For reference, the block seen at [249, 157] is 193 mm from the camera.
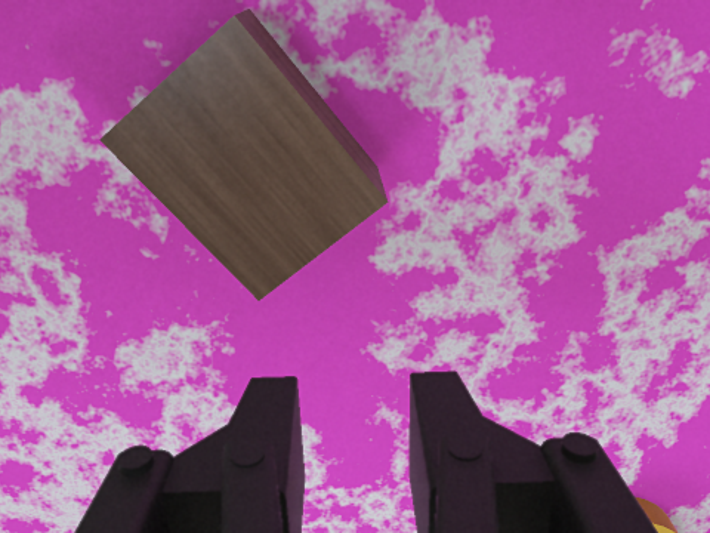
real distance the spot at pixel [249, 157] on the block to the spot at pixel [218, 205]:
18 mm
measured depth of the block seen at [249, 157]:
193 mm
